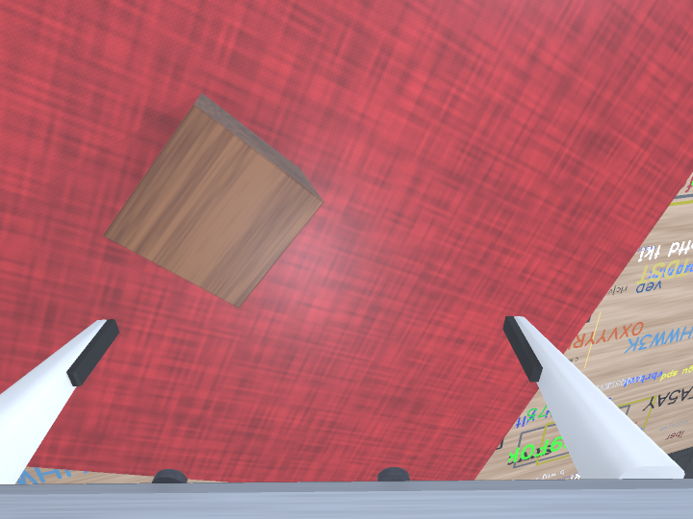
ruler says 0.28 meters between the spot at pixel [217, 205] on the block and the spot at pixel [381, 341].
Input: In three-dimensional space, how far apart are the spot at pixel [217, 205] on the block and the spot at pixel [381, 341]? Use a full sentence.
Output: Measured point to point, the spot at pixel [217, 205] on the block and the spot at pixel [381, 341] are 0.28 meters apart.
